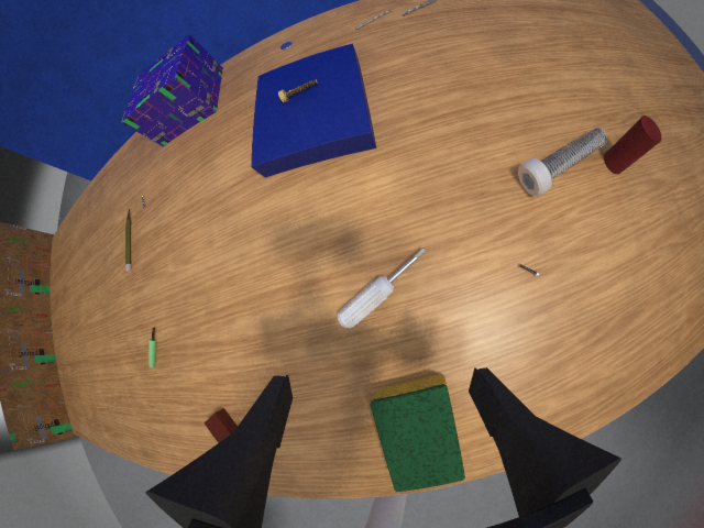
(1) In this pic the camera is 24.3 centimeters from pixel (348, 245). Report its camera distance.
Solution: 24.3 centimeters
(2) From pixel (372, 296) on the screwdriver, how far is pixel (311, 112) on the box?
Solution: 18.4 centimeters
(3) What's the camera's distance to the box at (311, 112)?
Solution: 23.9 centimeters
